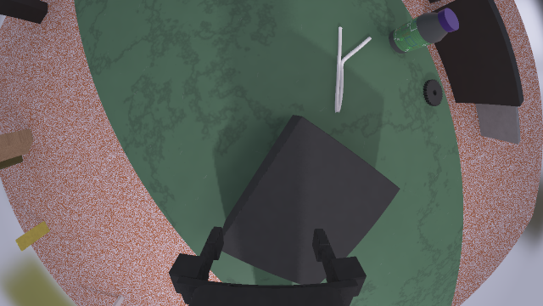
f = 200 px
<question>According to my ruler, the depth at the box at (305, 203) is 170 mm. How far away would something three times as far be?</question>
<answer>It works out to 510 mm.</answer>
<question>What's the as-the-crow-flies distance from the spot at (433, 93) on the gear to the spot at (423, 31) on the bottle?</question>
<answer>102 mm</answer>
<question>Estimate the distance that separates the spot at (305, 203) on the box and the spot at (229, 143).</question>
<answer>I get 103 mm.</answer>
